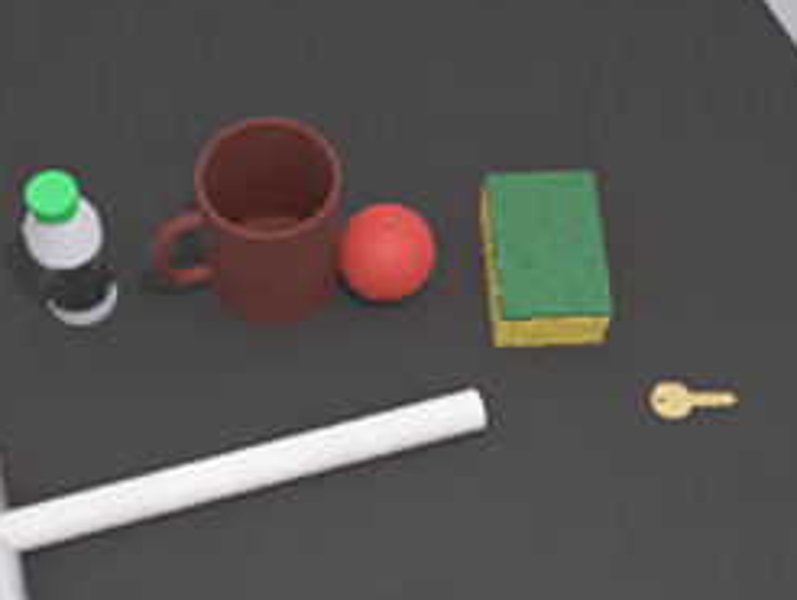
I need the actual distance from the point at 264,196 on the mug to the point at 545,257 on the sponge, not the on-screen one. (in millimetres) 193
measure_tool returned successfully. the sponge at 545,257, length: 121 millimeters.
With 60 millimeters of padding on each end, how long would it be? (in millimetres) 241
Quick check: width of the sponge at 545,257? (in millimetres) 81
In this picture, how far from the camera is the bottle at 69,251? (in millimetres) 892
